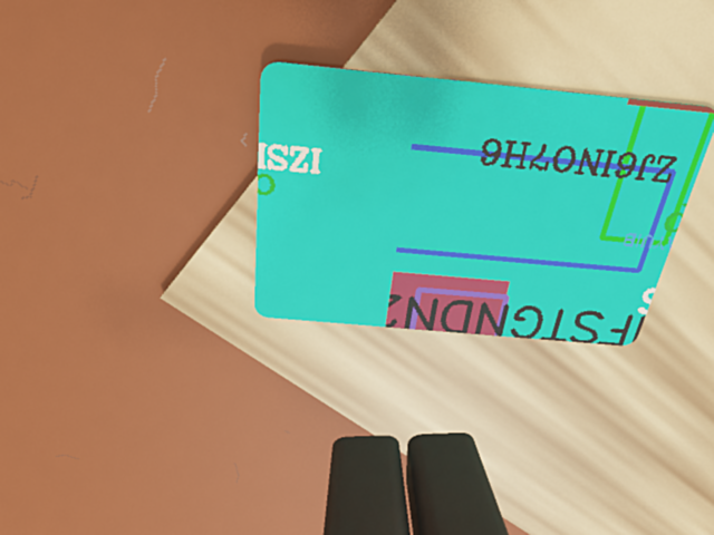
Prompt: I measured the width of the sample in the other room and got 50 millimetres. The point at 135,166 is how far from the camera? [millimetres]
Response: 121 millimetres

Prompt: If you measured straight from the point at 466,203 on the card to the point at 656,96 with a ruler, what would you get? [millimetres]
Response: 40 millimetres

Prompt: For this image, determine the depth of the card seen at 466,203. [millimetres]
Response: 122 millimetres

